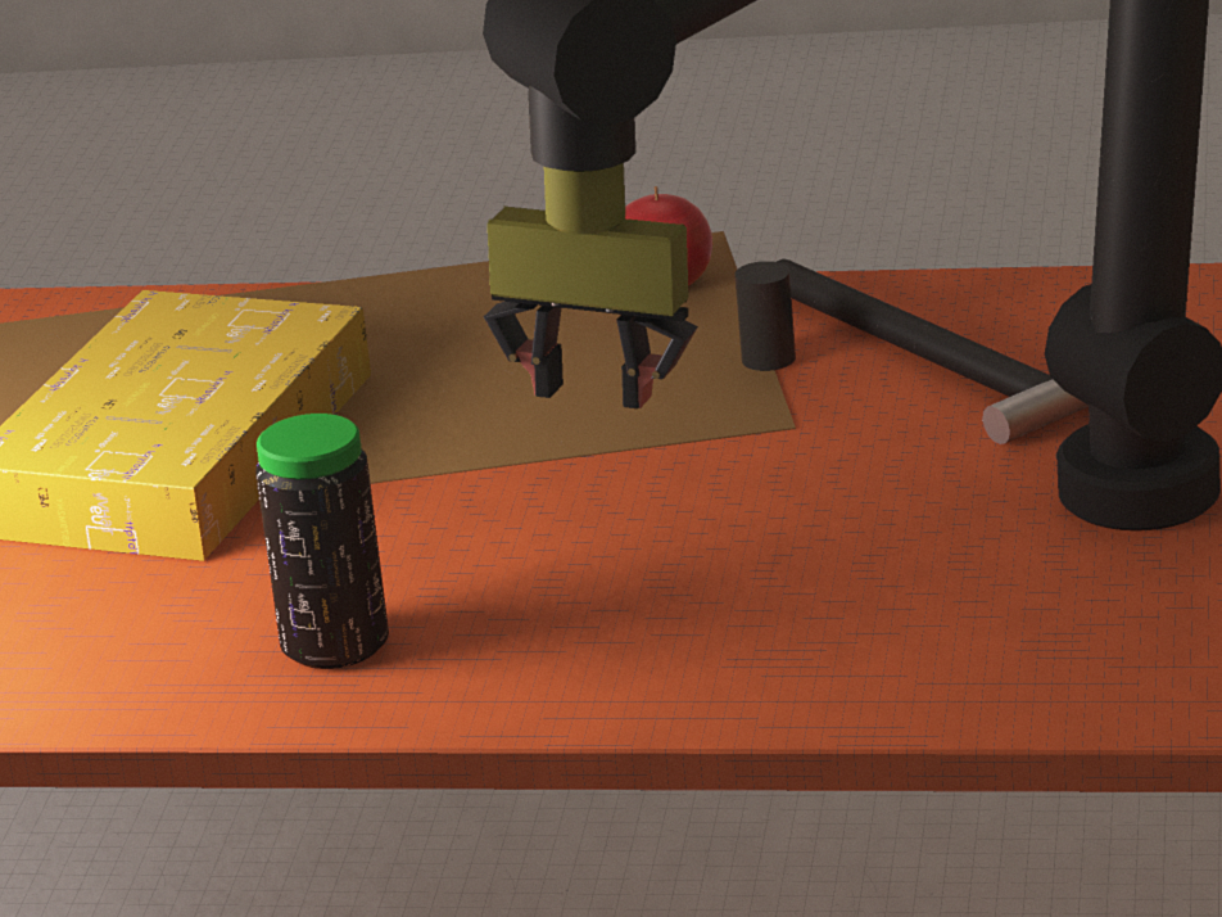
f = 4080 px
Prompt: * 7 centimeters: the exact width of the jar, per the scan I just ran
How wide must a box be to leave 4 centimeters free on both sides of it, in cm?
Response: 15 centimeters

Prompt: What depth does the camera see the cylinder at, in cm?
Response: 292 centimeters

